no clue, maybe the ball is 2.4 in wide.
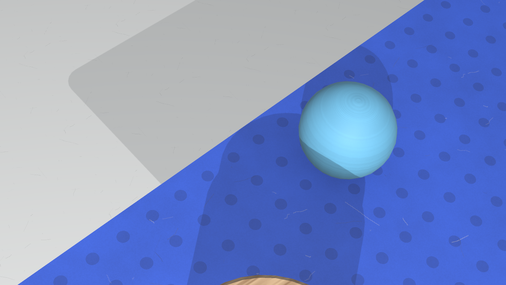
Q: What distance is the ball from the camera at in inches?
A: Around 16.4 in.
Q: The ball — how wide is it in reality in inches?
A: Somewhere near 2.2 in.
